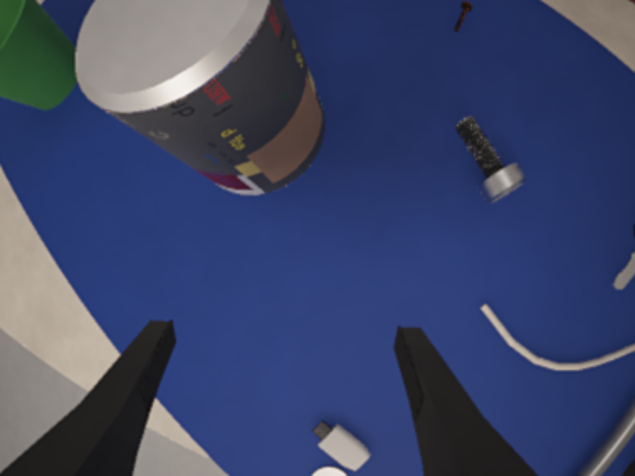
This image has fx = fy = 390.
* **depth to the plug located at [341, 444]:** 173mm
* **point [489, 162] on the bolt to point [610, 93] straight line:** 106mm
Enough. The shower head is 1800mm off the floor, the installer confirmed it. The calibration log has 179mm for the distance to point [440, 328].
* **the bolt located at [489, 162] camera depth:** 170mm
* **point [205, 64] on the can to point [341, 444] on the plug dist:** 170mm
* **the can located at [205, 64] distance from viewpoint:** 96mm
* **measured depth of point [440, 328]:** 179mm
